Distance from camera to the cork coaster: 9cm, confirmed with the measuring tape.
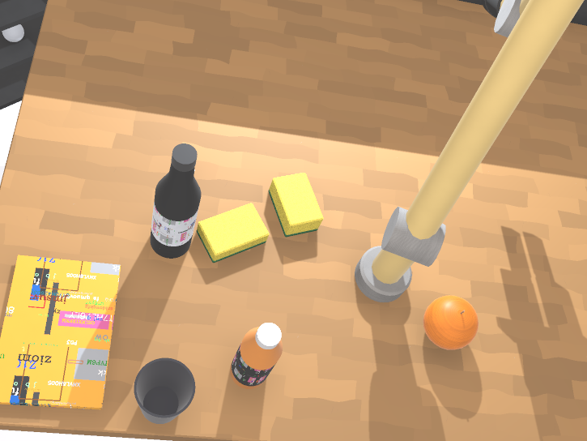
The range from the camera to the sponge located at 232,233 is 105cm.
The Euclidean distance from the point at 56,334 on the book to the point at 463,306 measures 57cm.
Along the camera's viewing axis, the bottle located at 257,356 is 88cm out.
